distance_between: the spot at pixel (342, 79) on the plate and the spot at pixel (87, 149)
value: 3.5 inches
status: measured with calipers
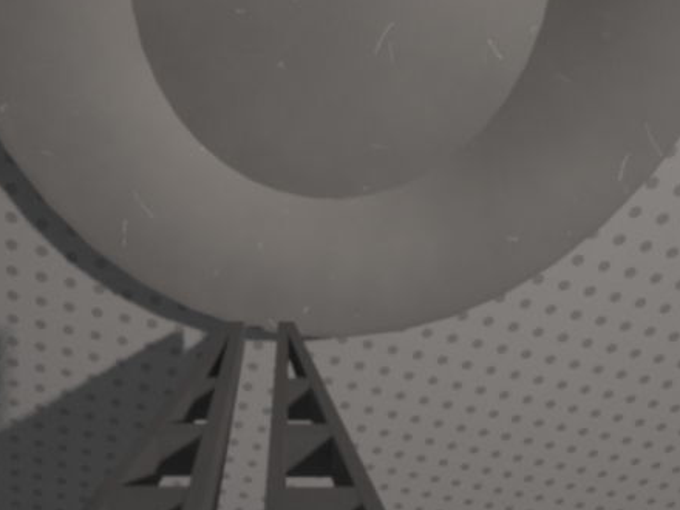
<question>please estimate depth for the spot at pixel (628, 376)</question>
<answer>Approximately 8.7 inches.</answer>
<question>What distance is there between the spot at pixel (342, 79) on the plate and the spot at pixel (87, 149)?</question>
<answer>3.5 inches.</answer>
